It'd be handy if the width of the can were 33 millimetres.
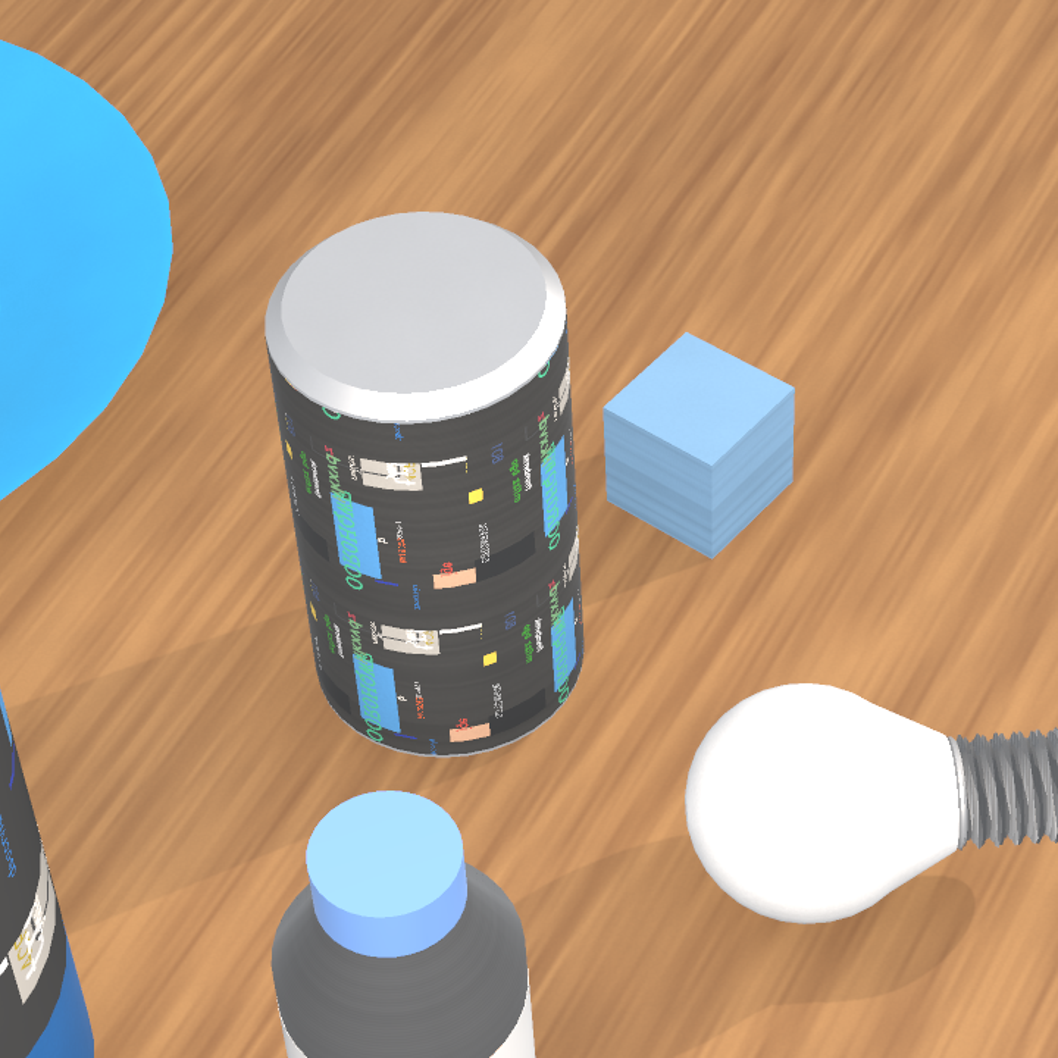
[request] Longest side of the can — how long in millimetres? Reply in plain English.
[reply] Along its longest axis, the can measures 132 millimetres.
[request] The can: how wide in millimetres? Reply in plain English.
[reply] The span of the can from edge to edge is 64 millimetres.
